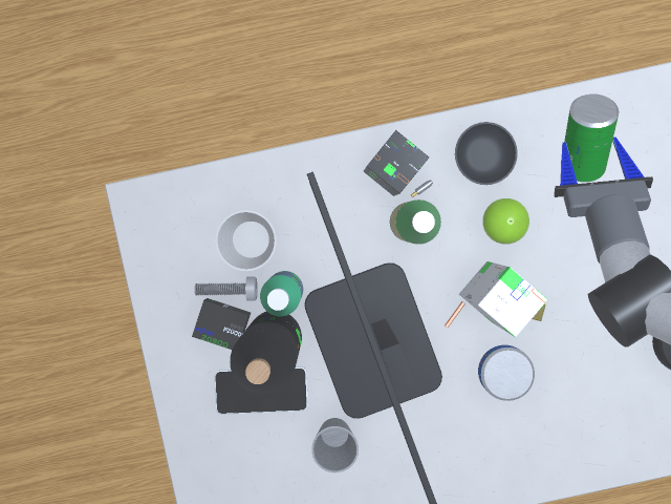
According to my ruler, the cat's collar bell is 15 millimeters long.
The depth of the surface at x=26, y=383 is 2079 millimeters.
